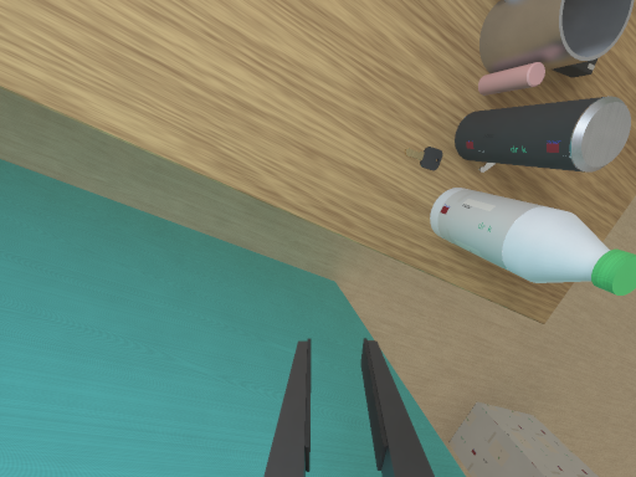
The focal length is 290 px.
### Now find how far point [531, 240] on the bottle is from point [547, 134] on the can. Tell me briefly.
About 8.3cm apart.

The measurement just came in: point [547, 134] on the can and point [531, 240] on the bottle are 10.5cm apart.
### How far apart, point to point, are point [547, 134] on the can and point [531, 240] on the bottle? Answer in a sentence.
I get 10.5cm.

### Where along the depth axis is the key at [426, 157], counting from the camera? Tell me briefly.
41.3cm.

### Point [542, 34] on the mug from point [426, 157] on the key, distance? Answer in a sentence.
I get 16.7cm.

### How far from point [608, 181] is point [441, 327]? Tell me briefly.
Straight line: 145.8cm.

